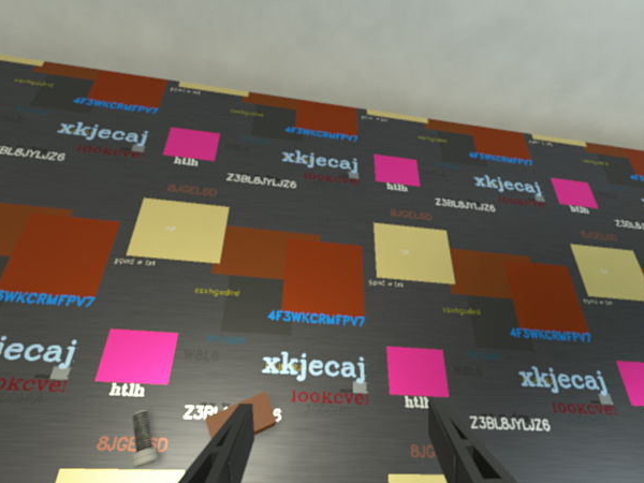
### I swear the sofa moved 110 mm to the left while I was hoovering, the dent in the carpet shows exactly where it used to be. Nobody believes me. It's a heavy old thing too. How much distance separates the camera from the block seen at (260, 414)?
325 mm

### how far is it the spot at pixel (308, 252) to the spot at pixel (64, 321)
232 mm

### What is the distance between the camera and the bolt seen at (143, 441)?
314 mm

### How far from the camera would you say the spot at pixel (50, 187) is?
431 mm

